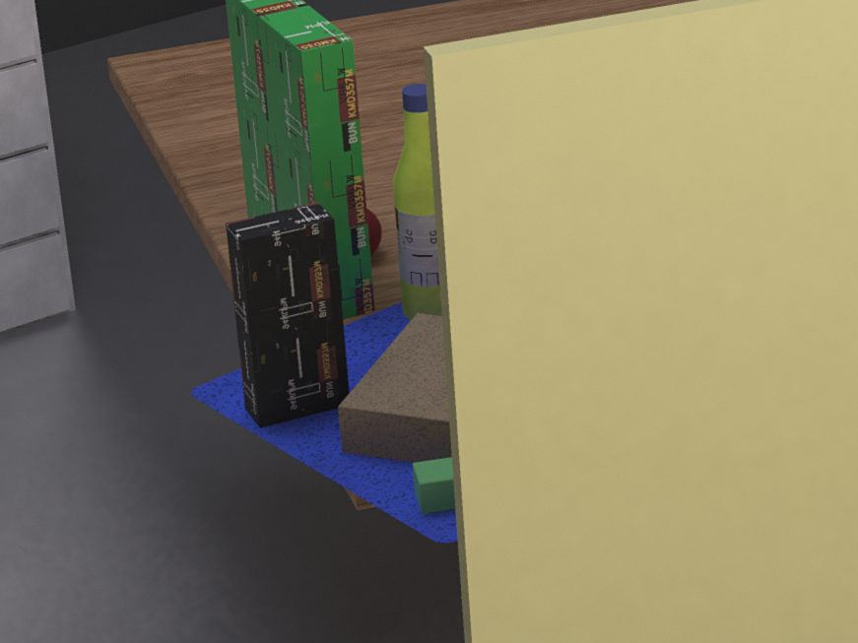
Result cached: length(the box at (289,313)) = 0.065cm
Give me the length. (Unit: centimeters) About 19cm, going by the photo. Is 0.065cm a typo?
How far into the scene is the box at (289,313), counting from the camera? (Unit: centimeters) about 255cm
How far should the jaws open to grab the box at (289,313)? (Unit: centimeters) about 9cm
